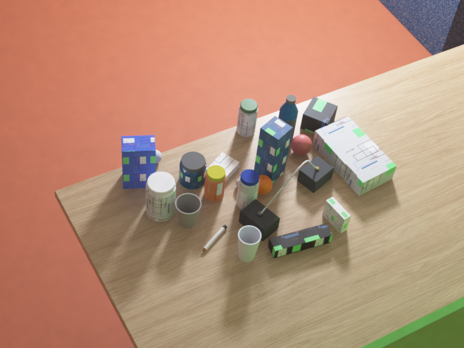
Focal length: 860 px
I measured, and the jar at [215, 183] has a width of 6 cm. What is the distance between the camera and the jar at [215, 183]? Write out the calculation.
Physical span = 6.0 cm (as stated)
Endpoints: (205, 182), (224, 184)
Span in the image = sqrt((224 - 205)^2 + (184 - 182)^2) = 19 px
Depth = focal length * physical span / span in the image = 860 * 6.0 / 19 = 271.6 cm
